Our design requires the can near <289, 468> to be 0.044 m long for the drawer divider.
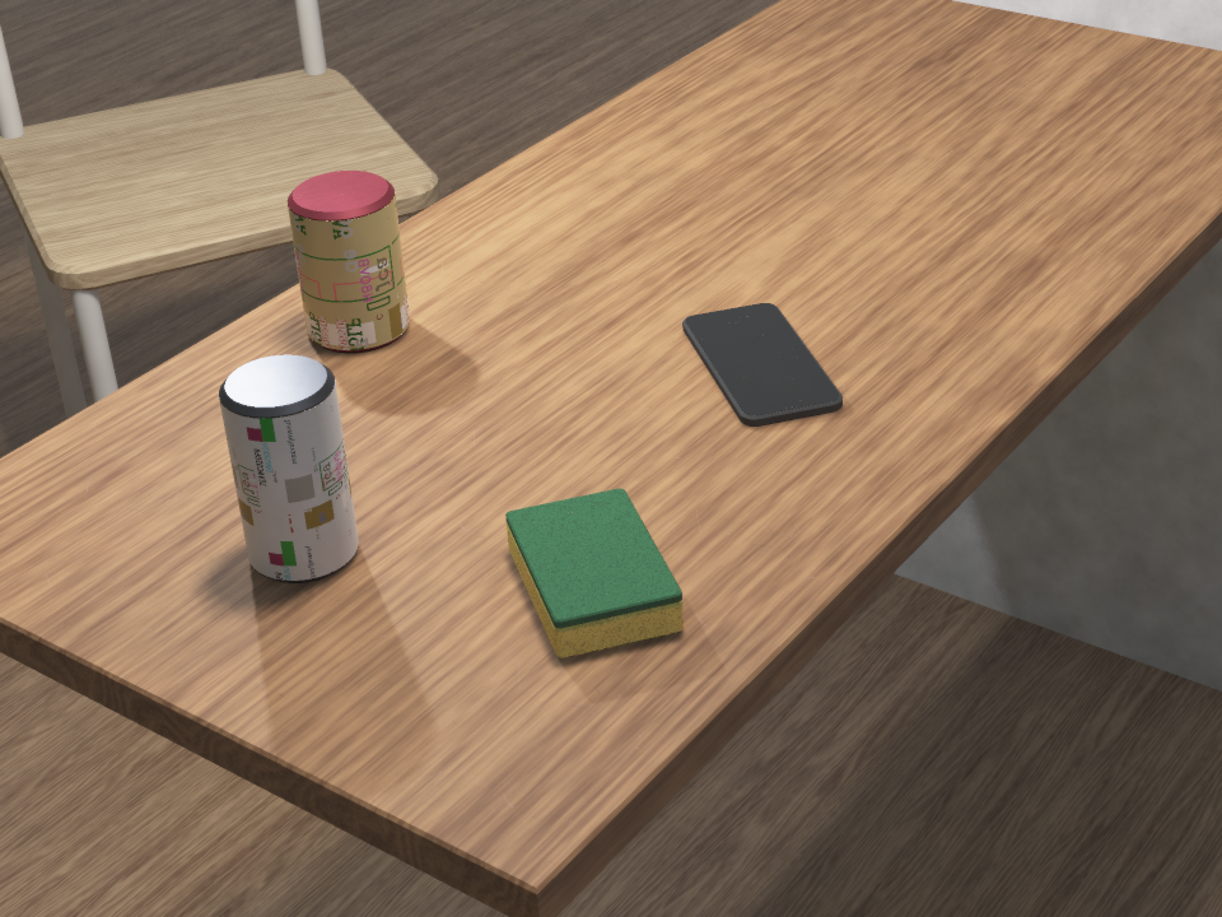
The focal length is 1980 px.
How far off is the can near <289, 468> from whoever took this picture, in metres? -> around 1.122 m
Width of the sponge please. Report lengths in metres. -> around 0.079 m
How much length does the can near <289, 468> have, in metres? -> around 0.134 m
